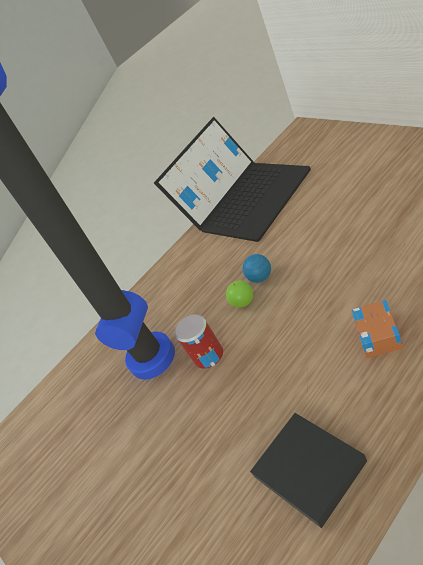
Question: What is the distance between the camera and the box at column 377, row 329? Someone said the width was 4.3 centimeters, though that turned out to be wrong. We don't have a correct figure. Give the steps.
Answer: Actual size ~ 7.1 cm
Edge pixels: (359, 334), (395, 323)
Size in pixels = sqrt((395 - 359)**2 + (334 - 323)**2) = 38 px
Focal length ~ 520 px
Distance from the camera = focal length * actual size / size in pixels = 520 * 7.1 / 38 = 97.2 cm
